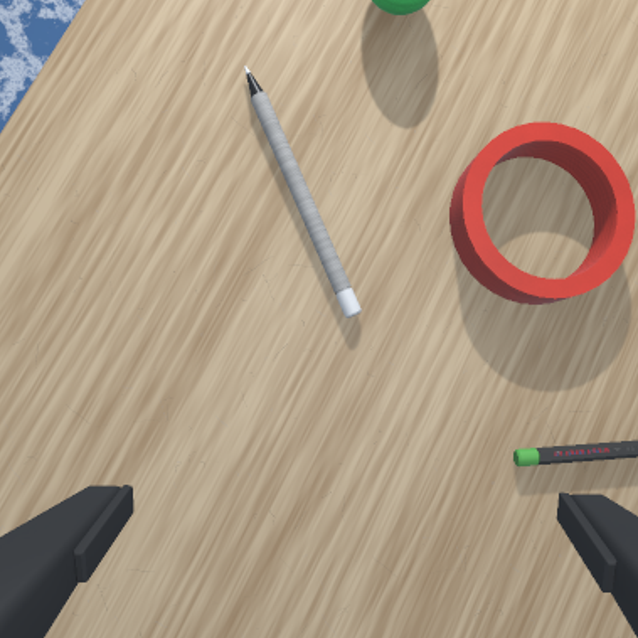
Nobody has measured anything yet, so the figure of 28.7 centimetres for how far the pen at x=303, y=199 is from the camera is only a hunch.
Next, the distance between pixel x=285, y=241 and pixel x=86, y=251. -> 10.3 centimetres
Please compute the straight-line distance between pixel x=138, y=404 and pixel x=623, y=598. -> 26.5 centimetres
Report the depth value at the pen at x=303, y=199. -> 32.5 centimetres
